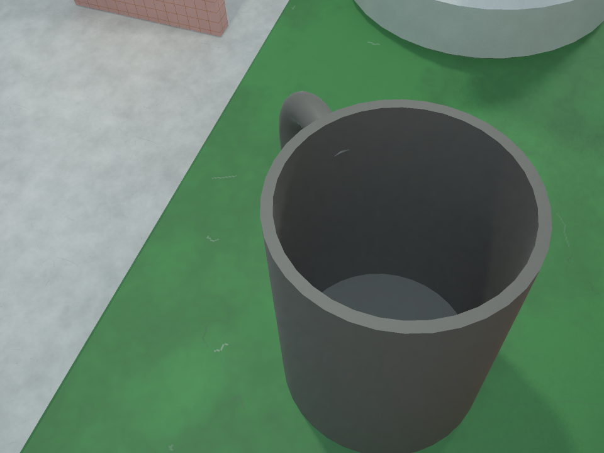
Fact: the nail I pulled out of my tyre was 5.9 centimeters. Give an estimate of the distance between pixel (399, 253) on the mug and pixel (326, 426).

6.5 centimeters

